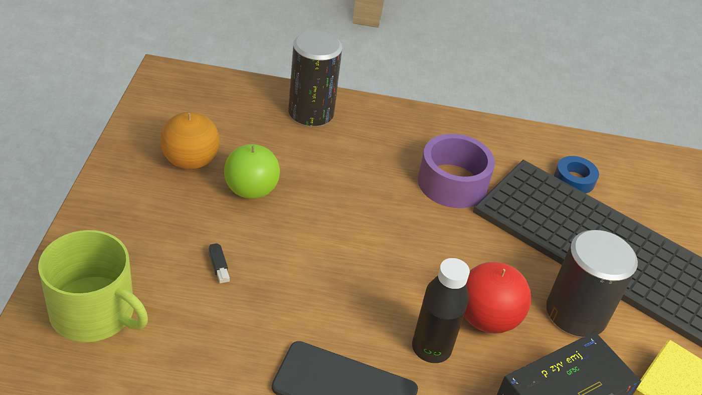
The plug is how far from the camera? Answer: approximately 0.989 metres
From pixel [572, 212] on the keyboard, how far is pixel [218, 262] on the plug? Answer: approximately 0.466 metres
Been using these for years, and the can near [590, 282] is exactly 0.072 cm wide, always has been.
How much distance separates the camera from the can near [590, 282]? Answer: approximately 0.919 metres
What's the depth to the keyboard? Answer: approximately 1.115 metres
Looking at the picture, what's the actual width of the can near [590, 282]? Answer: It looks closer to 0.072 metres, so I'd double-check that 0.072 cm.
